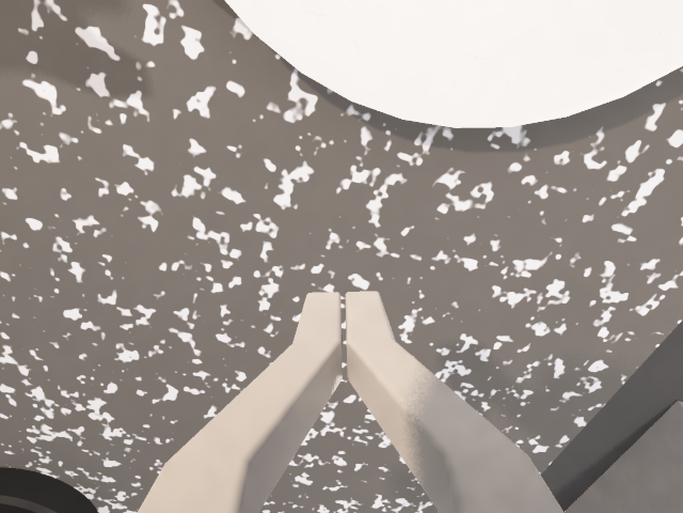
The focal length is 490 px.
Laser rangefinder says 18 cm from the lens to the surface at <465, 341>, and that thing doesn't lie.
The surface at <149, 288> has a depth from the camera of 17 cm.
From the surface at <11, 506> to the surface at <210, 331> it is 12.7 cm.
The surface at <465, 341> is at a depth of 18 cm.
